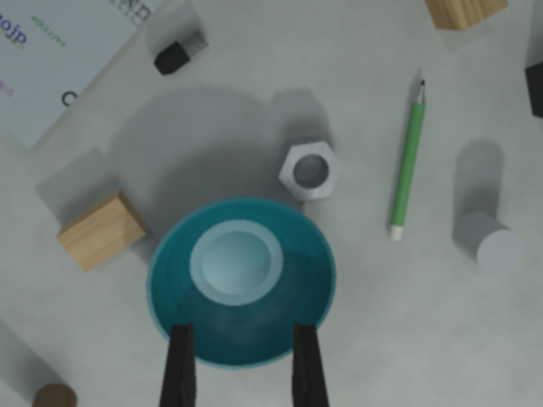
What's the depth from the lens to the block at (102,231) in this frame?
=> Roughly 36.5 cm.
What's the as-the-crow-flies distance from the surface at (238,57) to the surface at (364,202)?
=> Roughly 13.9 cm.
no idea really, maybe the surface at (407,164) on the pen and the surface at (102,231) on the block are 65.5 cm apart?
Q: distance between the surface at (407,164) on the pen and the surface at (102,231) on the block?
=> Roughly 21.3 cm.
